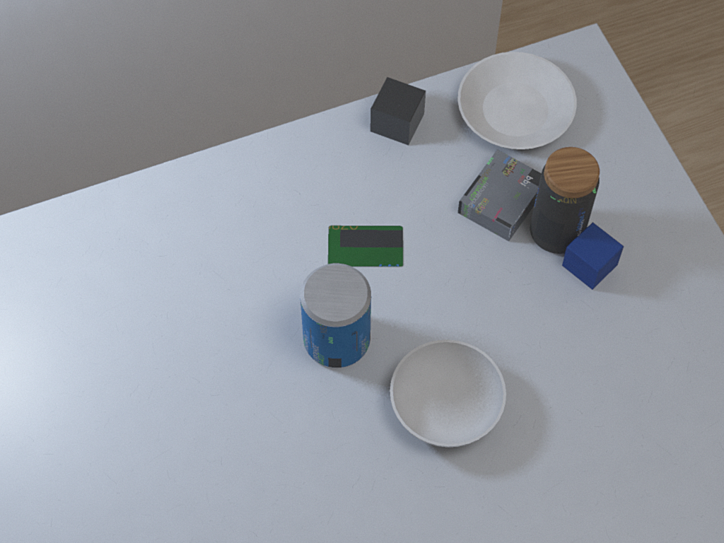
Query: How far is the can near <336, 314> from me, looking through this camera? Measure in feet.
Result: 4.8ft
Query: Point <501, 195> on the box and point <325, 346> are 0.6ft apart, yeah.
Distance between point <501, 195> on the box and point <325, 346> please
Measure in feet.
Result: 0.6ft
